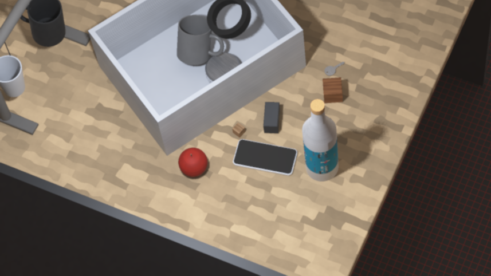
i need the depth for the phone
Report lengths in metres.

About 3.58 metres.

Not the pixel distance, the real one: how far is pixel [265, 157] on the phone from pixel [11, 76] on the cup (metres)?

Somewhere around 0.63 metres.

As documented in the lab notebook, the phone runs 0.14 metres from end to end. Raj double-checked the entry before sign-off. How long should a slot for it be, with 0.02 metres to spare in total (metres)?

That would be 0.16 metres.

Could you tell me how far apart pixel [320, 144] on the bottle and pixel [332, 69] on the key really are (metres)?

It comes to 0.34 metres.

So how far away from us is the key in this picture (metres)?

3.66 metres.

